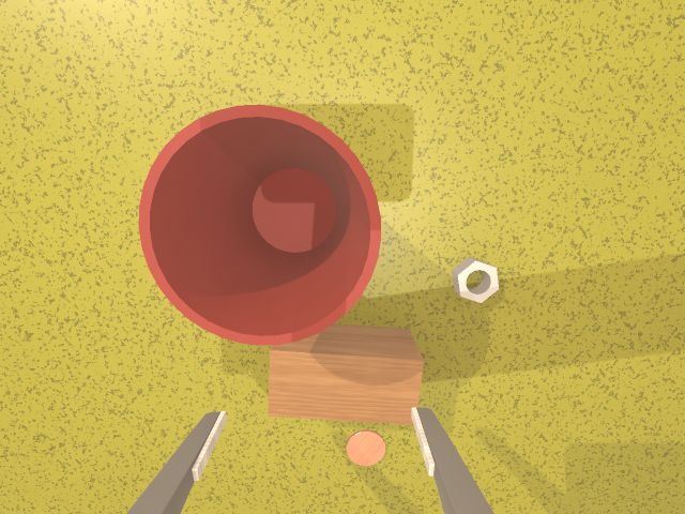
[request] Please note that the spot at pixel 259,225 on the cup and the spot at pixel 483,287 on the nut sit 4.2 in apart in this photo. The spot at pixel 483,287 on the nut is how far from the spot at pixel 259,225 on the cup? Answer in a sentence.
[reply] The 3D distance between the spot at pixel 259,225 on the cup and the spot at pixel 483,287 on the nut comes to 4.2 in.
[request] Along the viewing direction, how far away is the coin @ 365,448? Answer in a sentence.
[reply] The distance between the lens and the coin @ 365,448 is 7.4 in.
